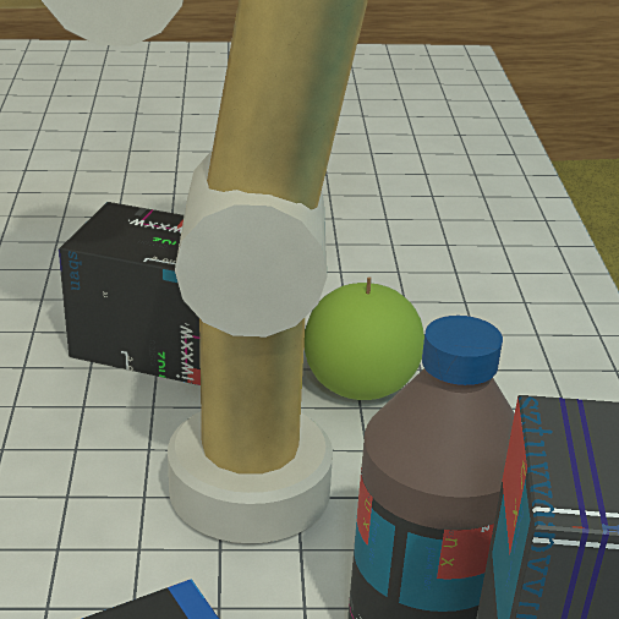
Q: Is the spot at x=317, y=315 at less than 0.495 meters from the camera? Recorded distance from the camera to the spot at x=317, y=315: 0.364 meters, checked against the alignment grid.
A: Yes.
